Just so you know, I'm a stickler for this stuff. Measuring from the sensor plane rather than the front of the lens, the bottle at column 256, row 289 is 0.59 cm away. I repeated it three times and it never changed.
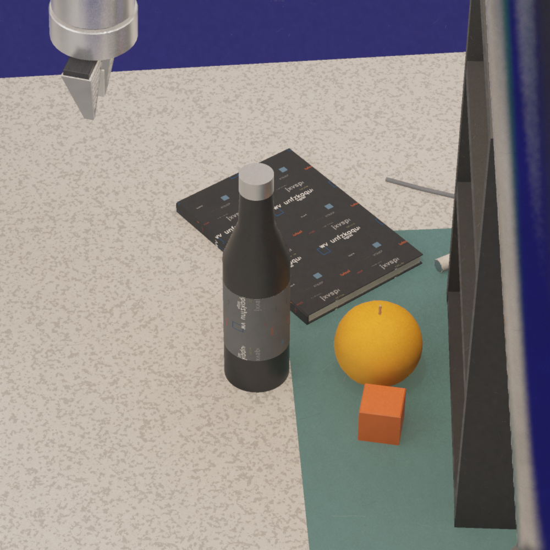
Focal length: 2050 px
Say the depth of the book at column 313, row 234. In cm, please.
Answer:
about 201 cm
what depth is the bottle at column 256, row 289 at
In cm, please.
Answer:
0.59 cm can't be right. It looks like about 178 cm.
